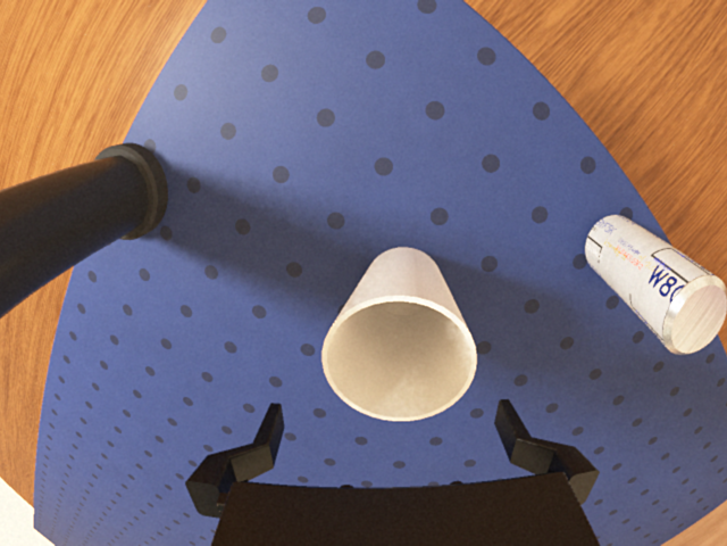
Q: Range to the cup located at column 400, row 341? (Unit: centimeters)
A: 30.3 centimeters
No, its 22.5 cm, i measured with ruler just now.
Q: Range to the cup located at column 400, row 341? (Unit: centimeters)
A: 22.5 centimeters
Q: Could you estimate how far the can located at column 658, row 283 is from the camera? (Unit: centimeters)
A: 13.8 centimeters
